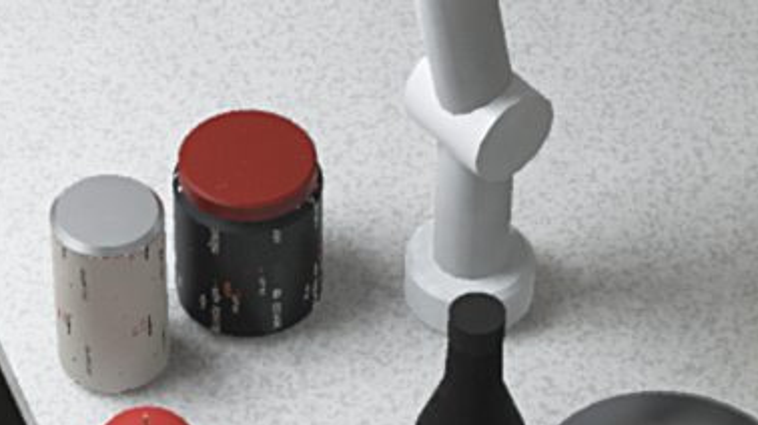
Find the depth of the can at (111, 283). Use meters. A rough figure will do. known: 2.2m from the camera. Based on your figure, 2.2m.
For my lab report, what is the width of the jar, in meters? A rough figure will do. 0.1m
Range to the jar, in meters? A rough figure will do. 2.2m.
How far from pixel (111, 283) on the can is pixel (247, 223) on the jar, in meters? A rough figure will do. 0.1m
